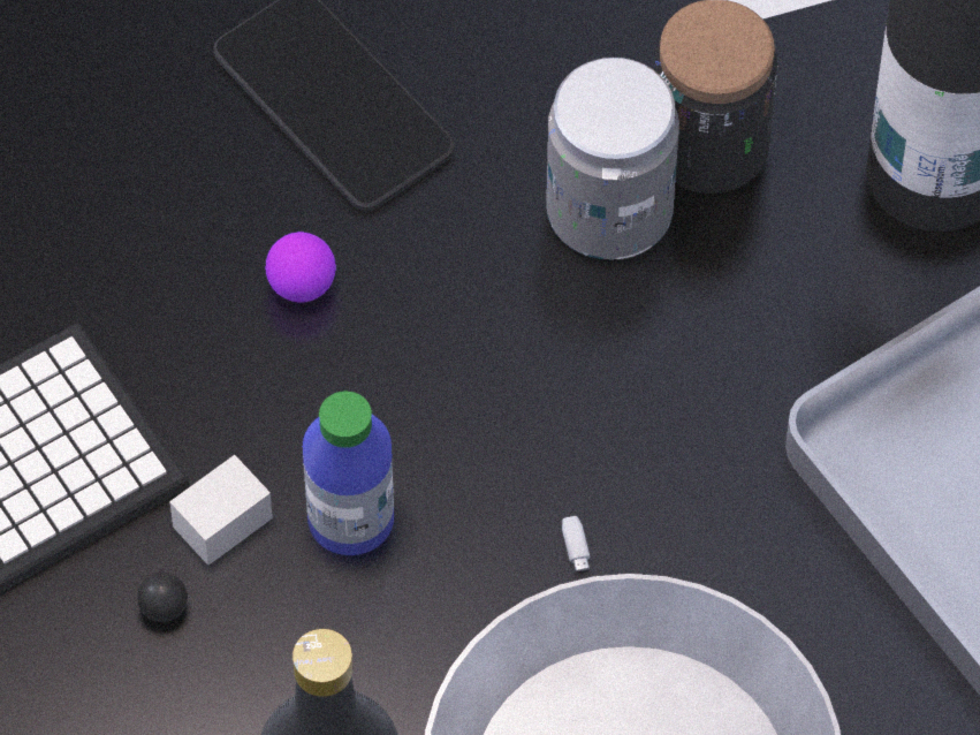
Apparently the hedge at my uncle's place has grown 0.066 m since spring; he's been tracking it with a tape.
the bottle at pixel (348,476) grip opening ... 0.05 m
